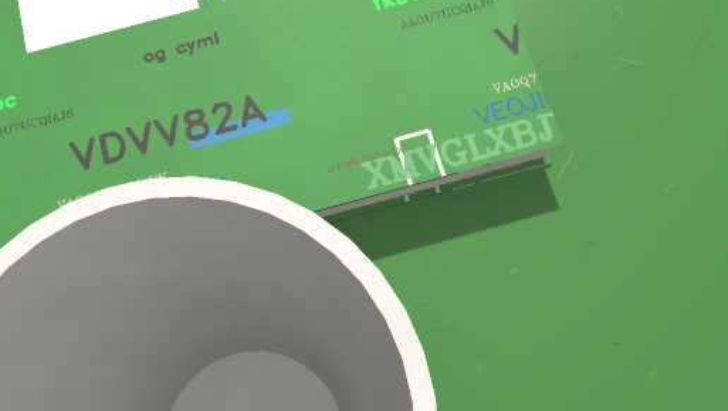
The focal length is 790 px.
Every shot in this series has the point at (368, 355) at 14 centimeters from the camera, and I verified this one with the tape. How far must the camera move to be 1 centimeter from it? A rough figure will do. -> 13 centimeters
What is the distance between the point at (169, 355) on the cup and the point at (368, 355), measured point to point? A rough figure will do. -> 7 centimeters
